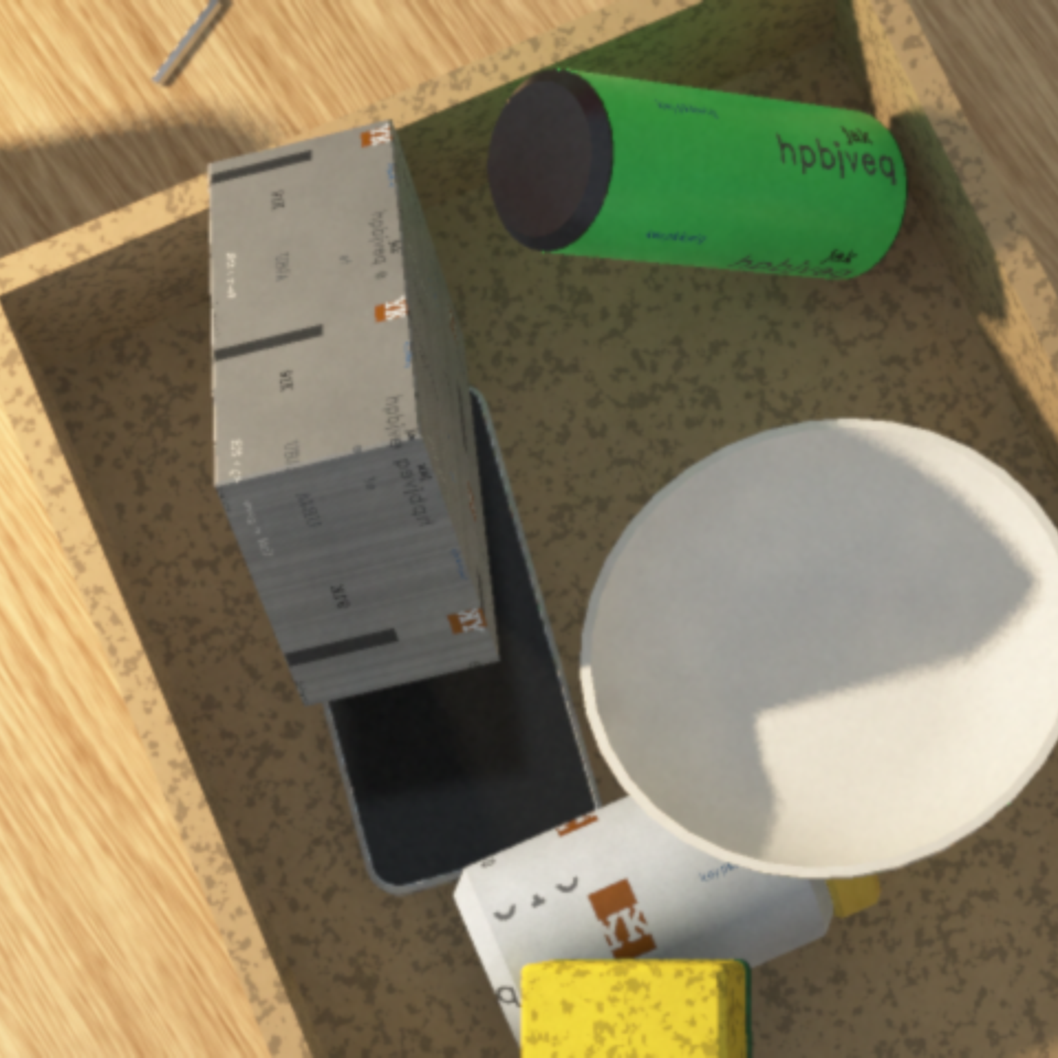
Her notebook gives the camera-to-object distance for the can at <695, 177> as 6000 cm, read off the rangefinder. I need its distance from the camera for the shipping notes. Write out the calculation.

6000 cm can't be right, so I'll go by the picture.
Physical size ~ 5.1 cm
Opposite edges: (687, 263), (708, 92)
Size in pixels = sqrt((708 - 687)**2 + (263 - 92)**2) = 172 px
Focal length ~ 3440 px
Distance from the camera = focal length * physical size / size in pixels = 3440 * 5.1 / 172 = 102.0 cm
